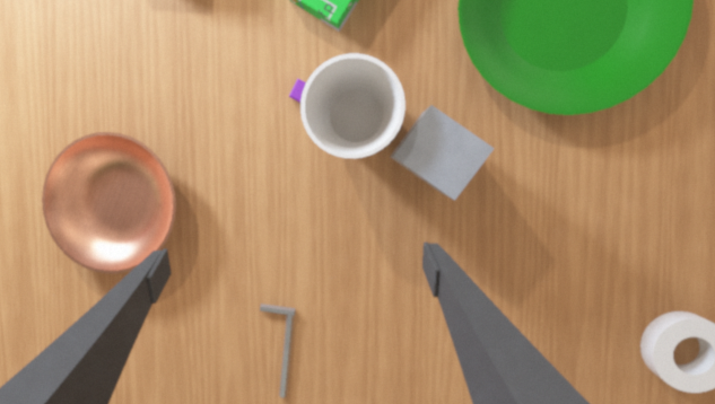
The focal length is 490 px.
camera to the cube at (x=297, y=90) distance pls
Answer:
about 0.43 m
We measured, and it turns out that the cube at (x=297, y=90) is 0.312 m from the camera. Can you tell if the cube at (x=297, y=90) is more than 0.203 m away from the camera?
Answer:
yes
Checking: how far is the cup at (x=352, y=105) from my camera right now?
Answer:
about 0.322 m
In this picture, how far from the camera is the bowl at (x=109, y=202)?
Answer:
about 0.333 m
